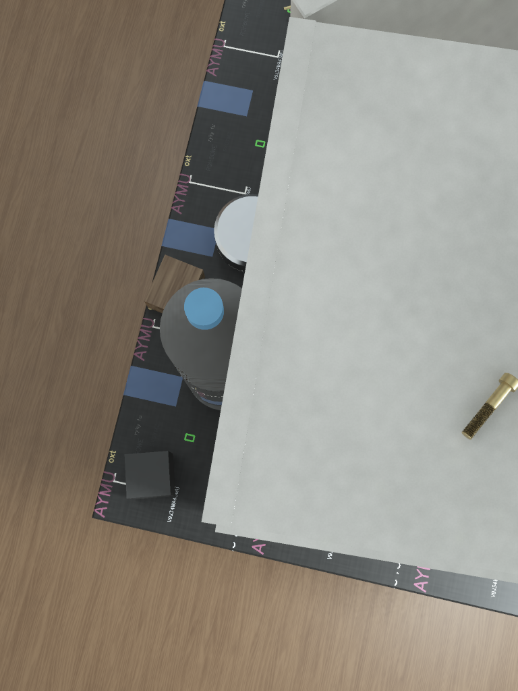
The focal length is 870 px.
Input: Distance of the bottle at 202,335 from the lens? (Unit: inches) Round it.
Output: Maybe 28 inches.
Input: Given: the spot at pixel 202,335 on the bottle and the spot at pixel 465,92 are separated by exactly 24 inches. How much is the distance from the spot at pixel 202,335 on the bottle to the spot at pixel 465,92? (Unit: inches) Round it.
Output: It comes to 24 inches.
